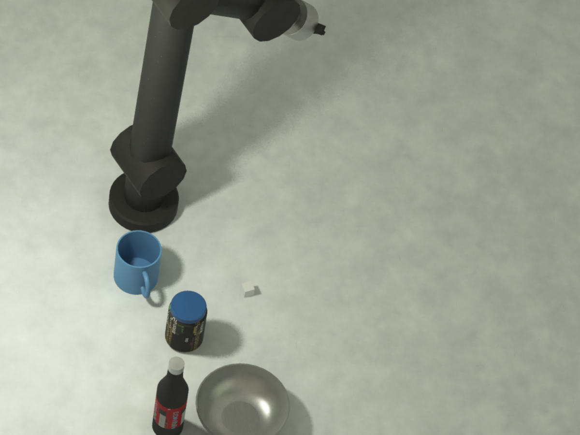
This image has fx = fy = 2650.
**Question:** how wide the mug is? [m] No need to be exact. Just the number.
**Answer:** 0.1

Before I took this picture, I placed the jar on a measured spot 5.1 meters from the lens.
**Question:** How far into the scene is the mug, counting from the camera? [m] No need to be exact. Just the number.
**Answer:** 5.3

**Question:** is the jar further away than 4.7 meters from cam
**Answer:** yes

